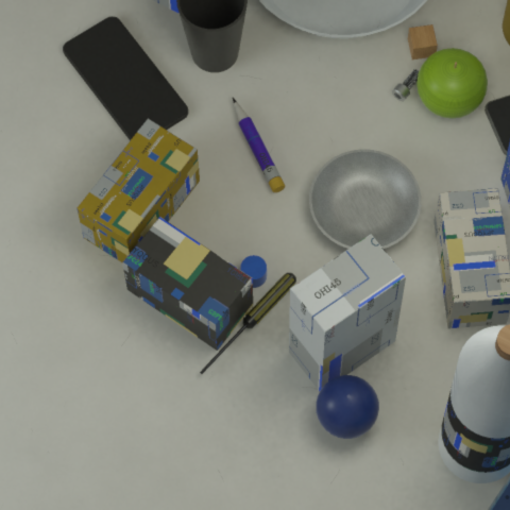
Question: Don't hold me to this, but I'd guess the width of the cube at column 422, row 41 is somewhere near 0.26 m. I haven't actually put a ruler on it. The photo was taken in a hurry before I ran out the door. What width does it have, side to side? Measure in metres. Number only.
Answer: 0.03

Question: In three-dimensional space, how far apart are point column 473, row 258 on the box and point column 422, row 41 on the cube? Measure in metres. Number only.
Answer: 0.3

